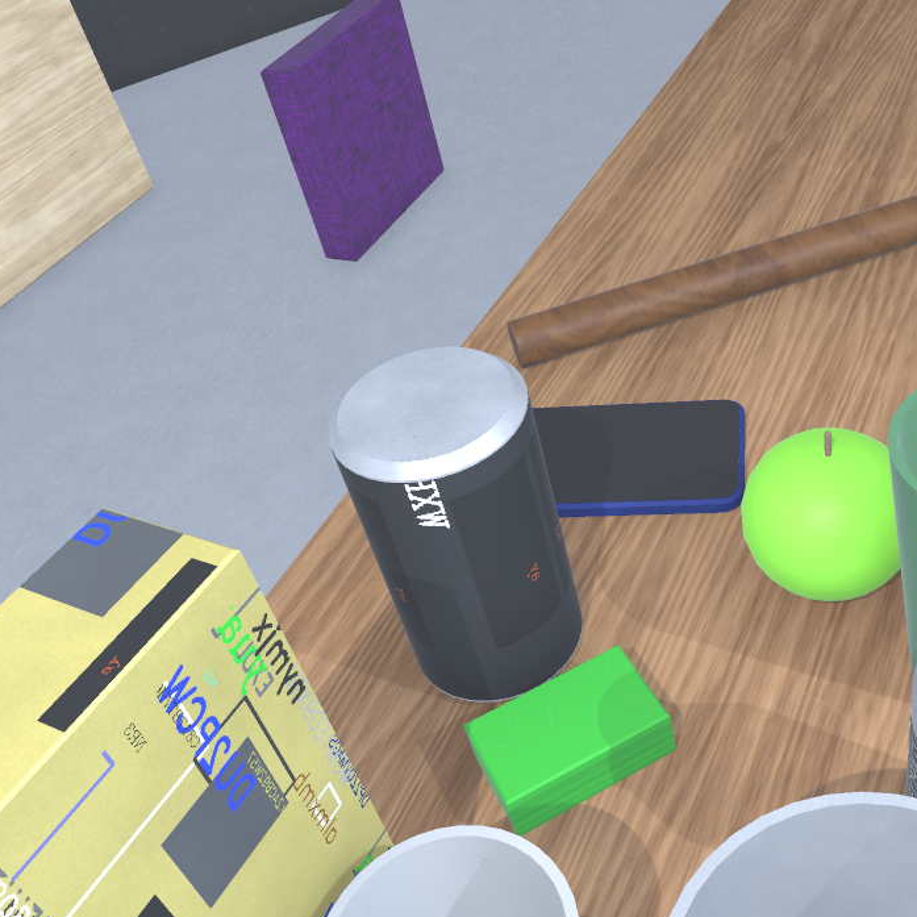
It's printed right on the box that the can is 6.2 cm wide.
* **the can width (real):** 6.2 cm
